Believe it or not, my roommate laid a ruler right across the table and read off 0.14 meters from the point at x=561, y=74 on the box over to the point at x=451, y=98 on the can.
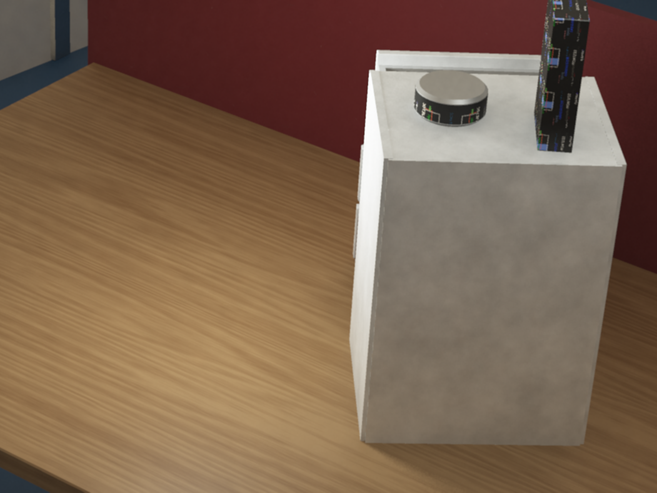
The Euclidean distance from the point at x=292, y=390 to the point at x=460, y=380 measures 0.24 meters.
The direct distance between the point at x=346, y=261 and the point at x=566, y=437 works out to 0.49 meters.
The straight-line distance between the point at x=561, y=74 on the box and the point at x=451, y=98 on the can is 0.14 meters.
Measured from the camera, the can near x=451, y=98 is 2.27 meters away.
